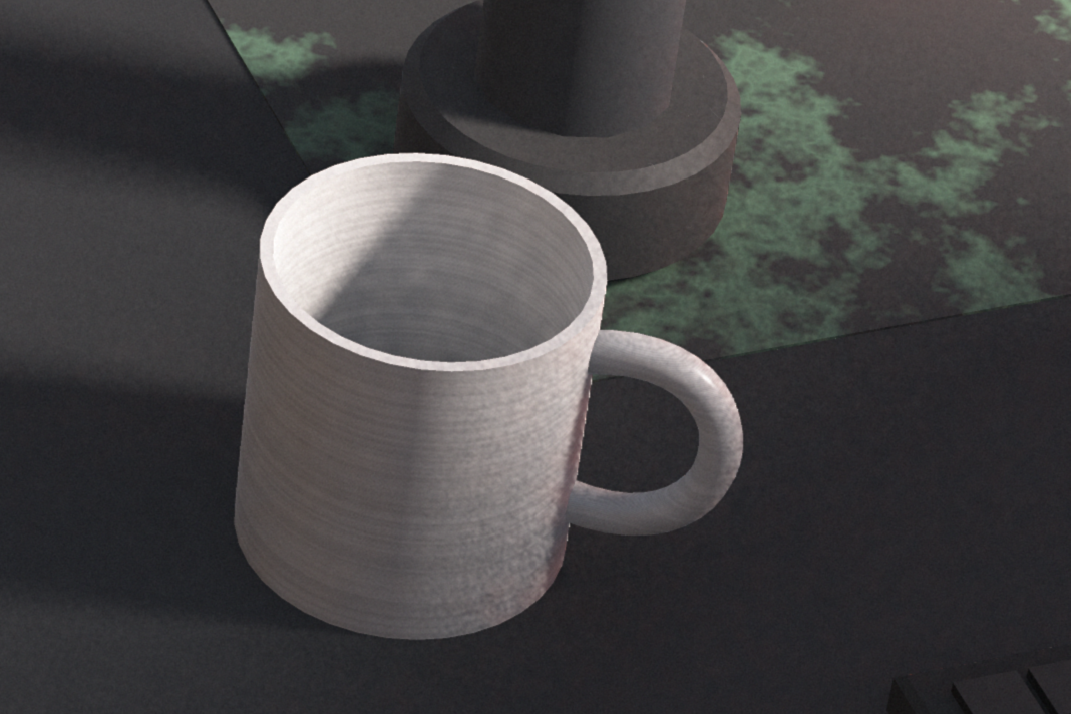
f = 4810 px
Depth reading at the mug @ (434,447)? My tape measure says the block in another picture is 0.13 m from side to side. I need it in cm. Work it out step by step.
Physical size ~ 11.2 cm
Edges: (246, 380), (741, 427)
Apparent size = sqrt((741 - 246)**2 + (427 - 380)**2) = 497 px
Distance from the camera = focal length * physical size / apparent size = 4810 * 11.2 / 497 = 108.4 cm
